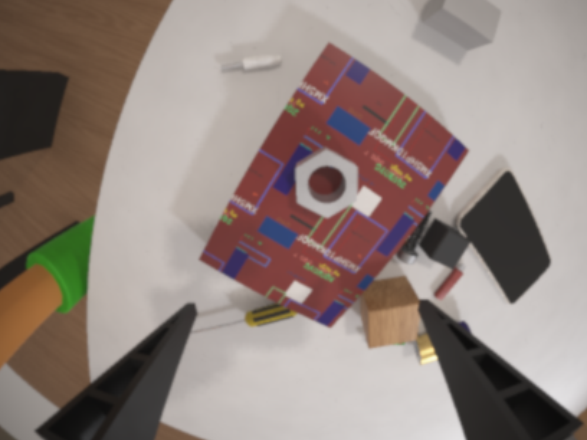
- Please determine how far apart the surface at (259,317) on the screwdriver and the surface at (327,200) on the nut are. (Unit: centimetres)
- about 13.2 centimeters
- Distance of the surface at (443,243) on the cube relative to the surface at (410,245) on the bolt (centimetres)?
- about 2.9 centimeters
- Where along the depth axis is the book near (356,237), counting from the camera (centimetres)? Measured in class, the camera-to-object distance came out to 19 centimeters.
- 19 centimeters
